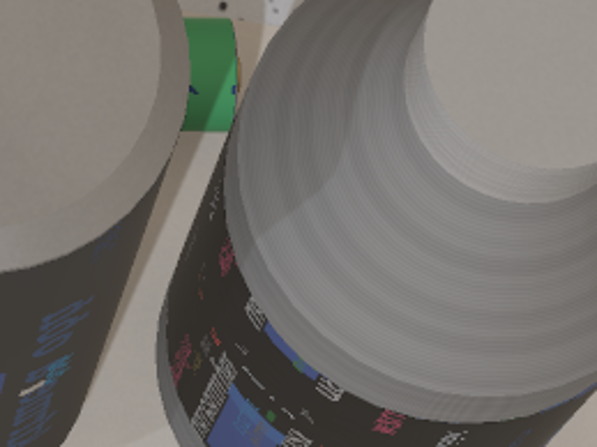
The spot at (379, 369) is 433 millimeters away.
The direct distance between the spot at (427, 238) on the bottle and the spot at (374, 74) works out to 22 millimeters.
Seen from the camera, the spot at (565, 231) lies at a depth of 420 millimeters.
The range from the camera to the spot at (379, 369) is 433 millimeters.
